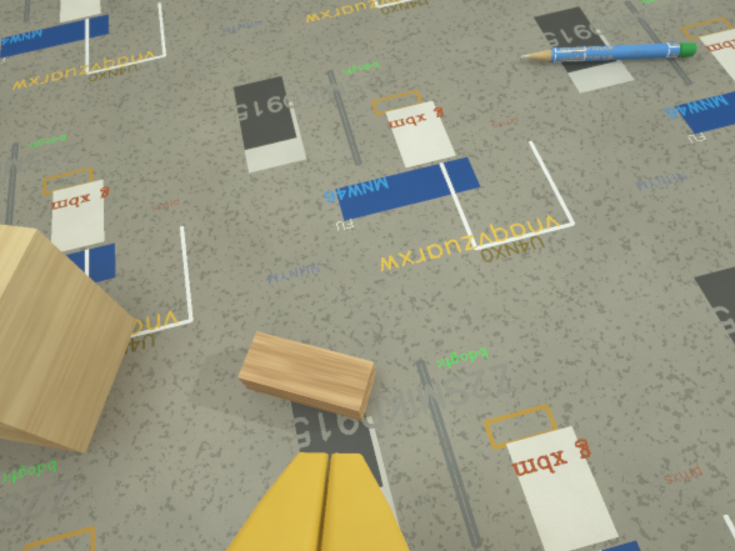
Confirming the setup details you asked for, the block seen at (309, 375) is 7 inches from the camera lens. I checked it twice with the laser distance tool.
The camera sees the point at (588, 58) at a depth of 9.7 inches.
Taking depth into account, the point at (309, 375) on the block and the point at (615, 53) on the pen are 7.6 inches apart.
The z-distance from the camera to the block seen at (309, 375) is 7 inches.
